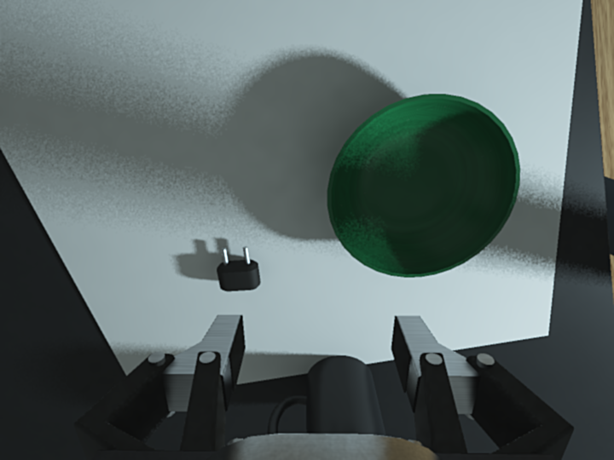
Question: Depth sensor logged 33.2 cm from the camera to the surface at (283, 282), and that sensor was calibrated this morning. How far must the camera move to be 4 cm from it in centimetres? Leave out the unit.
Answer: 29.2

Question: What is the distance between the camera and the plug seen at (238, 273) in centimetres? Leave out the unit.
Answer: 30.5

